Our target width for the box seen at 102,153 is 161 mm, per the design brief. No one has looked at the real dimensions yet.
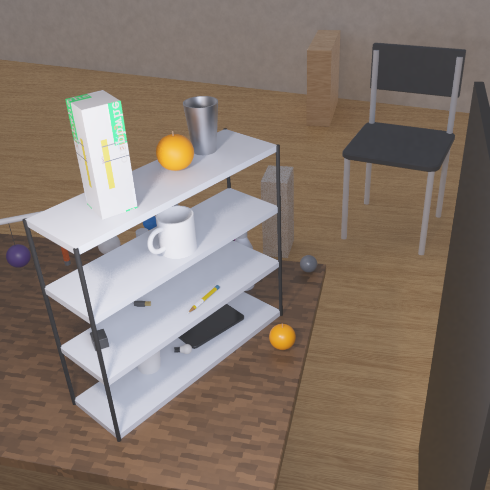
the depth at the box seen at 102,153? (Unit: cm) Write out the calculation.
Physical span ≈ 9.1 cm
Edge pixels: (77, 159), (128, 149)
Span in pixels = √((128 − 77)² + (159 − 149)²) = 52 px
Focal length ≈ 630 px
Distance = focal length × physical span / span in pixels = 630 × 9.1 / 52 = 110.2 cm
